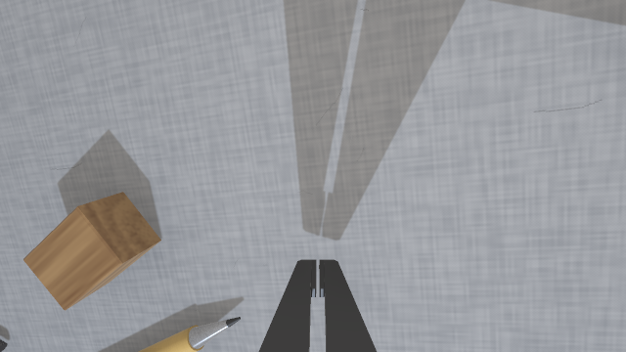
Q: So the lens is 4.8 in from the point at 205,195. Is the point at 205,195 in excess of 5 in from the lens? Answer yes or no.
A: no
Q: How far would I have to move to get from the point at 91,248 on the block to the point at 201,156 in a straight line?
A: 1.9 in
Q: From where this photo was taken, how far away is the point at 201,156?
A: Depth: 4.7 in.
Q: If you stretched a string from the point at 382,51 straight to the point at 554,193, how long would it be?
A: I get 2.7 in.
